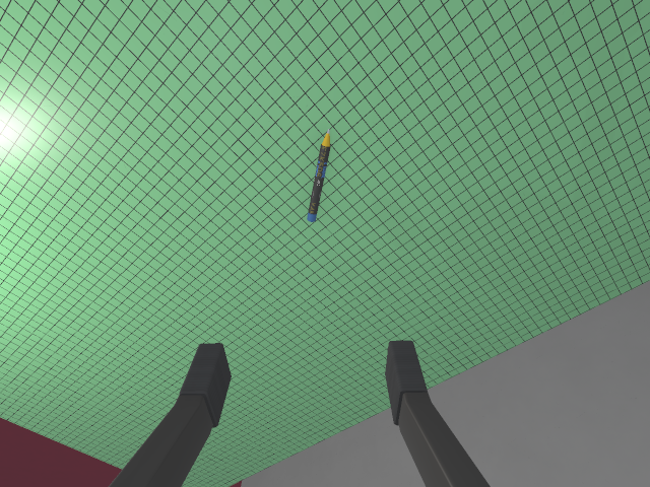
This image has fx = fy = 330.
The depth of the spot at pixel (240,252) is 16.2 in.
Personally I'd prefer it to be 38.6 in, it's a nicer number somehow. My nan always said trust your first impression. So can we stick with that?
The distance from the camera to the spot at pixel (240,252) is 16.2 in.
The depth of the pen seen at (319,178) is 13.9 in.
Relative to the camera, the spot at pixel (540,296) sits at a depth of 17.7 in.
